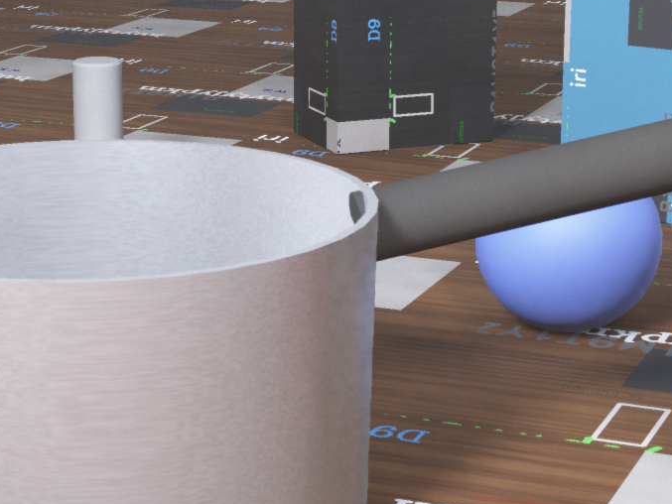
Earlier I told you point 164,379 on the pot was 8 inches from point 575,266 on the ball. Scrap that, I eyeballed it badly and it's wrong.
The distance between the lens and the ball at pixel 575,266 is 29 inches.
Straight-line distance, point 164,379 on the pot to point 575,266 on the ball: 10 inches.
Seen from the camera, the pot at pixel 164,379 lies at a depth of 20 inches.
